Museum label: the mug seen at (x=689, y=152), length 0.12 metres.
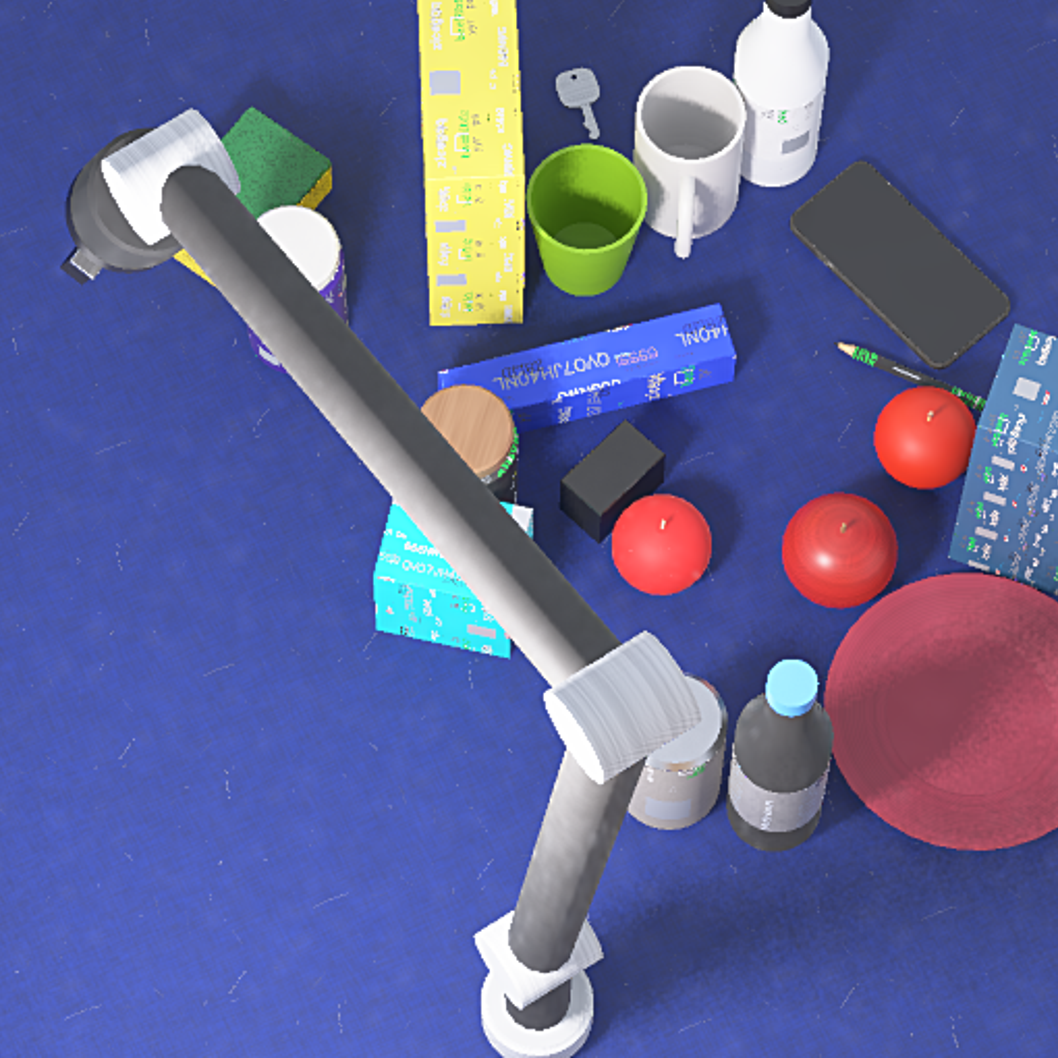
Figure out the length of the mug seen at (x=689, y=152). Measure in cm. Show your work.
True span = 12.0 cm (your figure)
Answer: 12.0 cm
